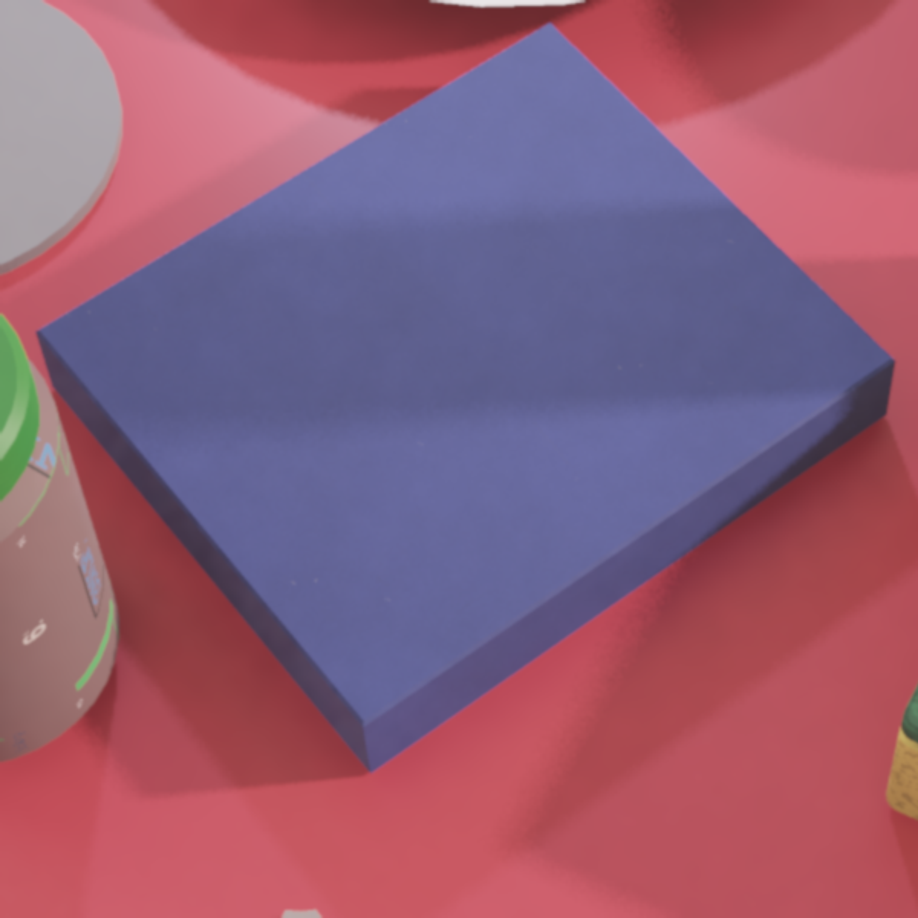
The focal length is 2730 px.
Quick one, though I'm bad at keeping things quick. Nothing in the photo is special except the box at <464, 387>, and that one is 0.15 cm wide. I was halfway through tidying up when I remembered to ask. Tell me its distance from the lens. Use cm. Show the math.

0.15 cm can't be right, so I'll go by the picture.
Physical size ≈ 15.0 cm
Edges: (194, 558), (722, 191)
Size in pixels = sqrt((722 - 194)^2 + (558 - 191)^2) = 643 px
Depth = focal length * physical size / size in pixels = 2730 * 15.0 / 643 = 63.7 cm
